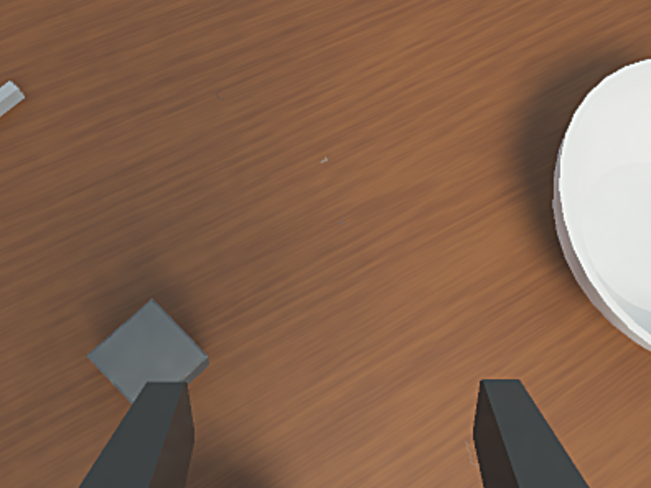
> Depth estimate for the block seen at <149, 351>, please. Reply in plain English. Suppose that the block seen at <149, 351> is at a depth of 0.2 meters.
I'll go with the given 0.2 meters.
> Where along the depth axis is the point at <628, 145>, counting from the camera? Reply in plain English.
Depth: 0.27 meters.
